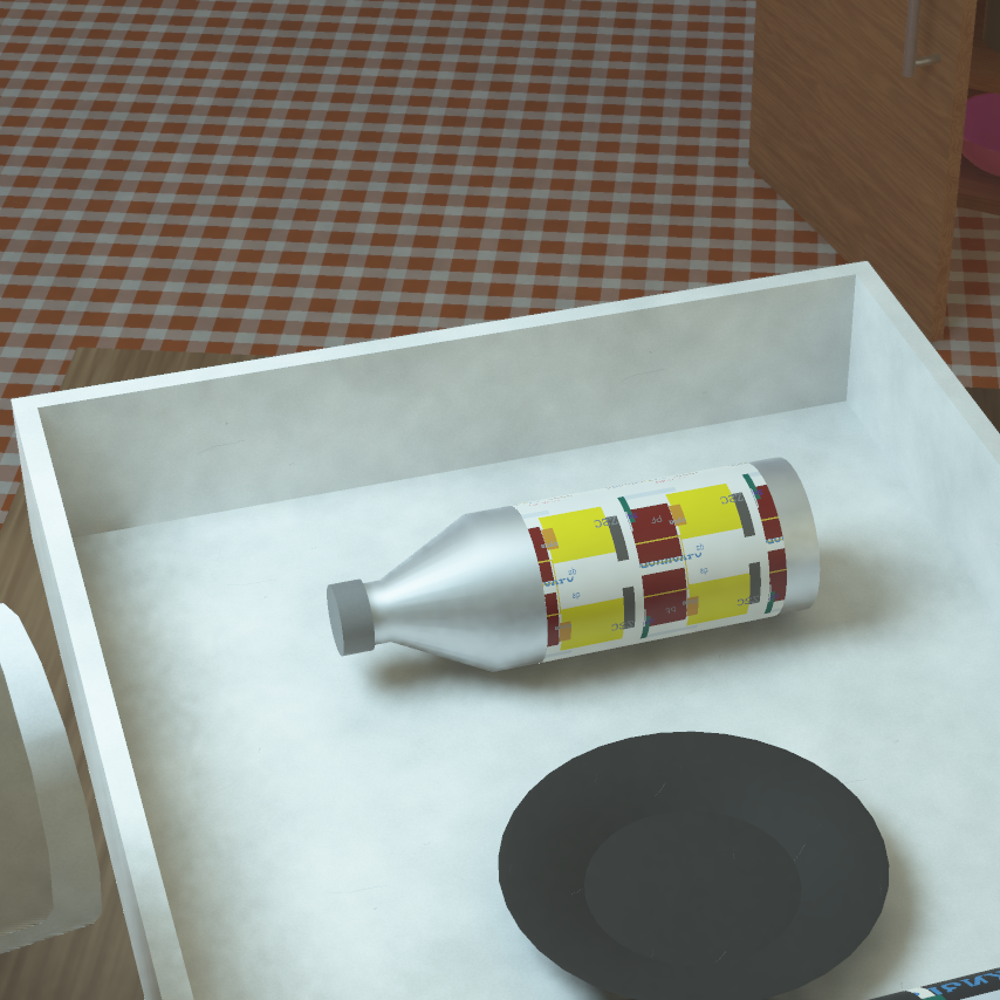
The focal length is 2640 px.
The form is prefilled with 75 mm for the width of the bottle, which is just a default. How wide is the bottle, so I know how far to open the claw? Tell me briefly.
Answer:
Looks like 66 mm.
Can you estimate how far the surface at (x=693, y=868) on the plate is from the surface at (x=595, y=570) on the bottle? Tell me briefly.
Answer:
It's about 136 mm.
